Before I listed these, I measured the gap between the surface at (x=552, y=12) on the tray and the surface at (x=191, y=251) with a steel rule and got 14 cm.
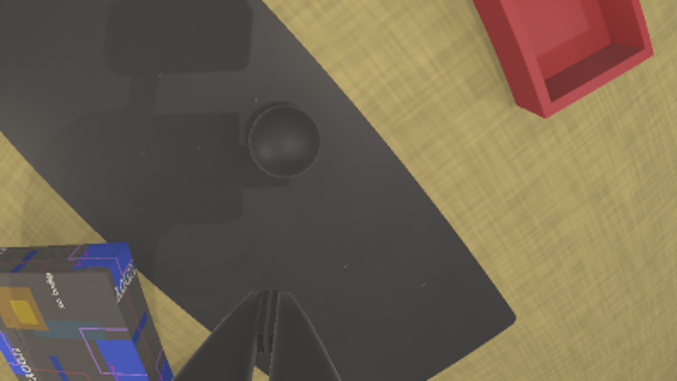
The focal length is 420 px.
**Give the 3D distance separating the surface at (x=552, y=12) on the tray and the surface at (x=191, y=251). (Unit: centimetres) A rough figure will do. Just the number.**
14

